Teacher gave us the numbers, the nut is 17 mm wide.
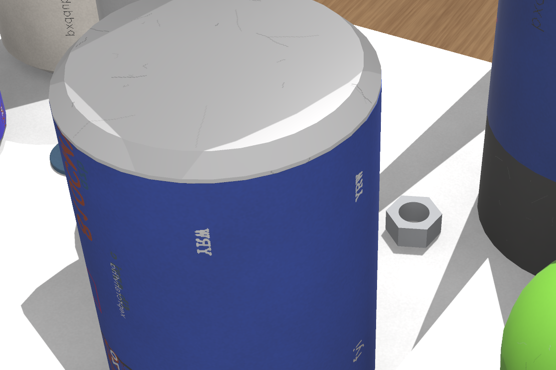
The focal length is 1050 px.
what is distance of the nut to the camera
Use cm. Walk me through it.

Real size ~ 1.7 cm (your figure)
Opposite edges: (385, 219), (441, 223)
Size in pixels = sqrt((441 - 385)**2 + (223 - 219)**2) = 56 px
Depth = focal length * real size / size in pixels = 1050 * 1.7 / 56 = 31.9 cm
